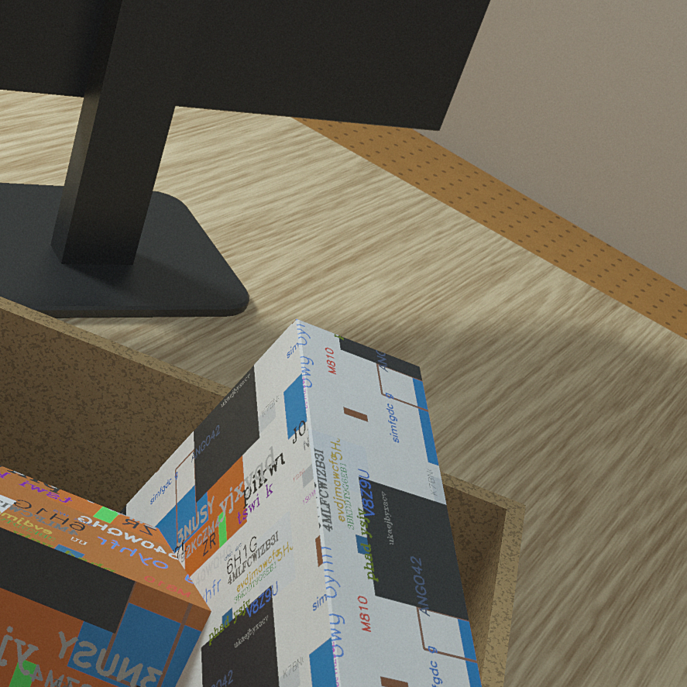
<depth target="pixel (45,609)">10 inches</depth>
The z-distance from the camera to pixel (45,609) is 10 inches.
